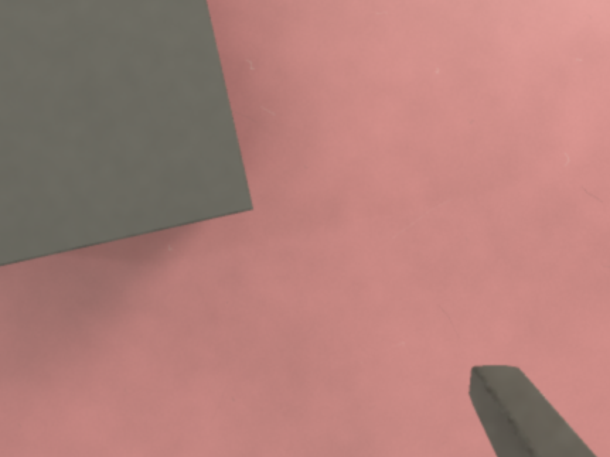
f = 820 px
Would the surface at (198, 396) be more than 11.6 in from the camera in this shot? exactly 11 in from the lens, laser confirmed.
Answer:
No
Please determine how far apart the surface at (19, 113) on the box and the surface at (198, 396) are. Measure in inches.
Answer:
5 in
